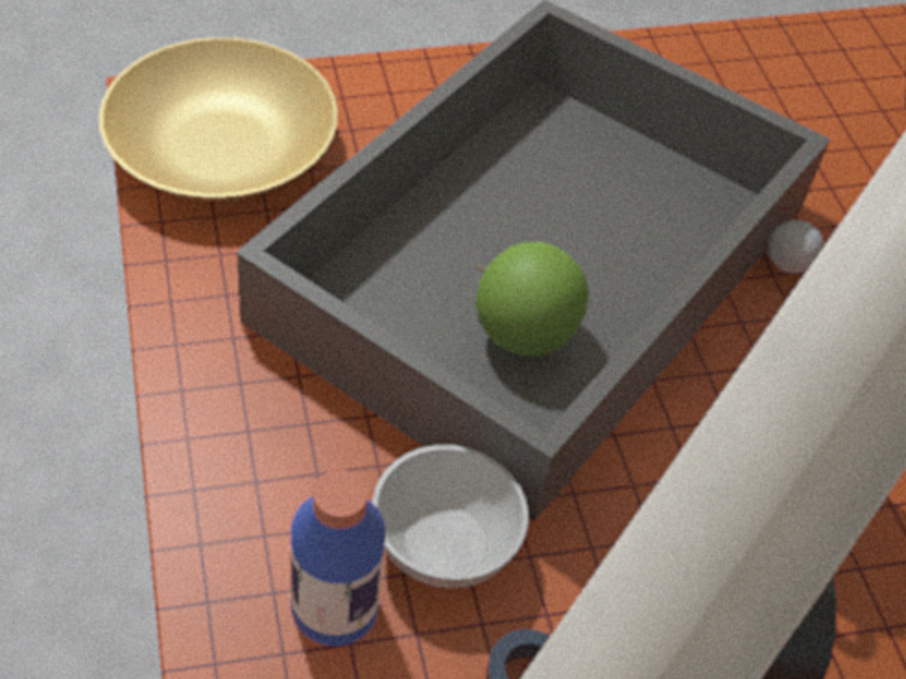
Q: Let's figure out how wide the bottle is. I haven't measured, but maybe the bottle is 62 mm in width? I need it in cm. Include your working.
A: Distance from the camera ≈ 75.6 cm
Endpoints: (292, 558), (382, 558)
Apparent size = 382 − 292 = 90 px
Focal length ≈ 1340 px
Real size = distance from the camera × apparent size ÷ focal length = 75.6 × 90 ÷ 1340 = 5.1 cm
